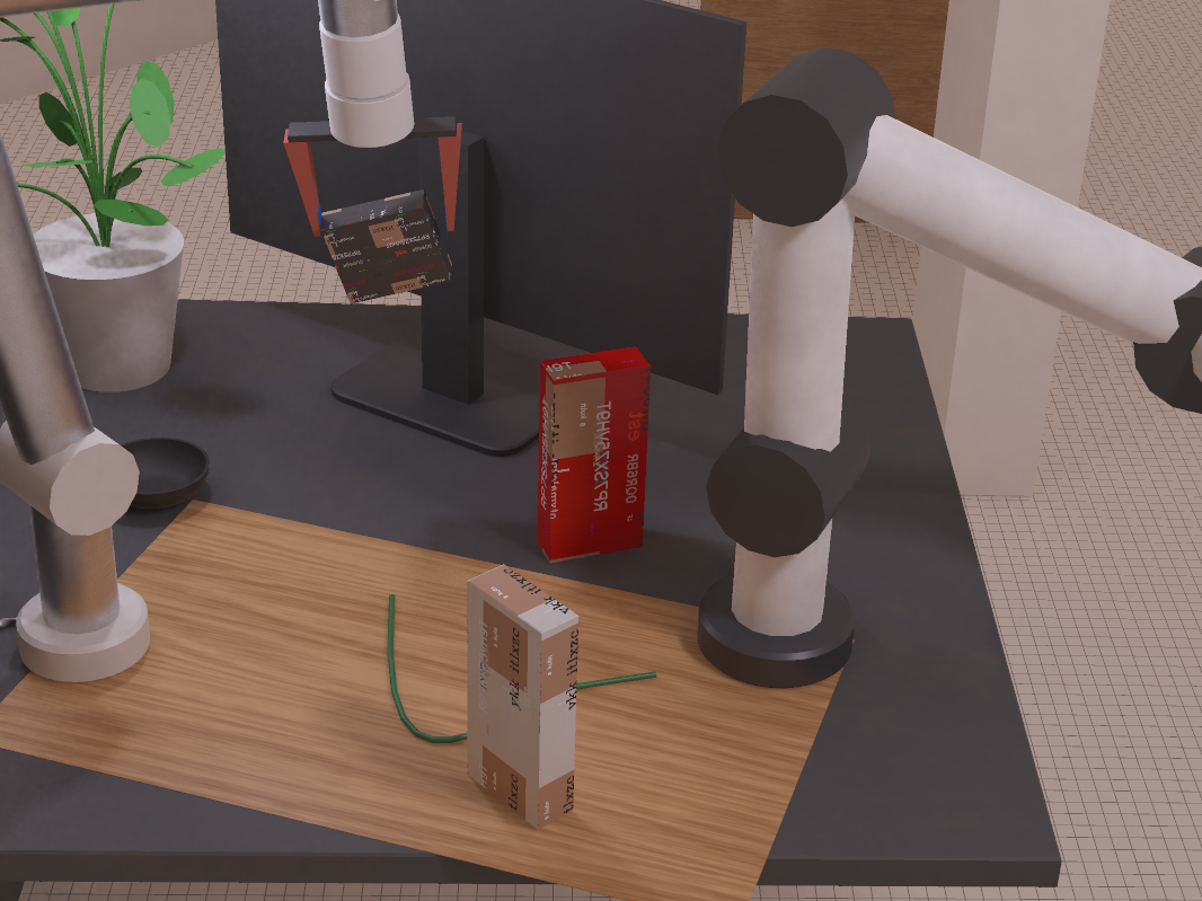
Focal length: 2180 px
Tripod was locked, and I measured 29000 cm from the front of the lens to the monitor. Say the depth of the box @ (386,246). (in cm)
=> roughly 180 cm
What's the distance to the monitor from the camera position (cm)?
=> That 29000 cm doesn't fit this picture. I'd estimate 198 cm.
